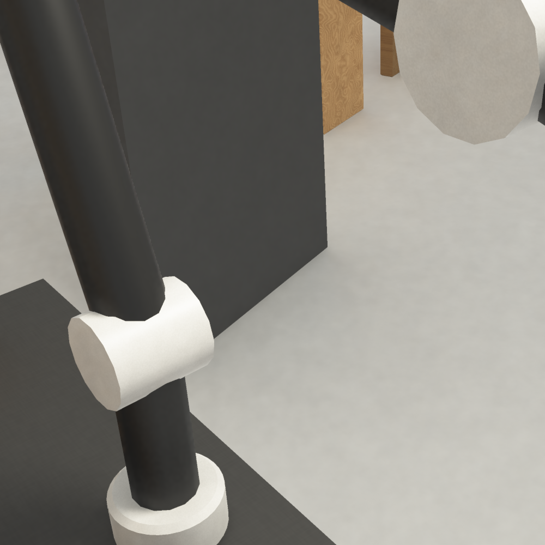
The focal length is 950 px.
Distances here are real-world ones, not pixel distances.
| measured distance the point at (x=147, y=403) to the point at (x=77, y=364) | 5 centimeters |
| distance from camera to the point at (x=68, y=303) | 83 centimeters |
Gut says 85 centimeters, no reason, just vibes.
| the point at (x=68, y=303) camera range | 83 centimeters |
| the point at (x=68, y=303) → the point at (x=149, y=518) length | 32 centimeters |
